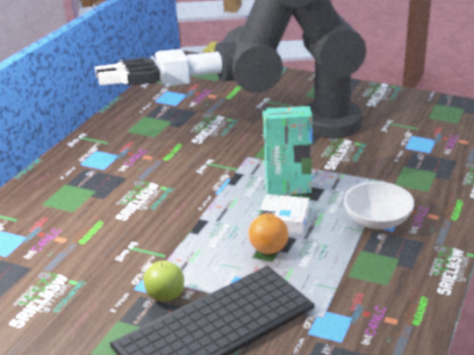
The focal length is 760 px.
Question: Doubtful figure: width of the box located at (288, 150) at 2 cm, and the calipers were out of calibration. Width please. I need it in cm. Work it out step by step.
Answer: Distance from the camera ≈ 147.6 cm
Opposite edges: (265, 150), (310, 150)
Size in pixels = 310 - 265 = 45 px
Actual size = distance from the camera * size in pixels / focal length = 147.6 * 45 / 760 = 8.7 cm
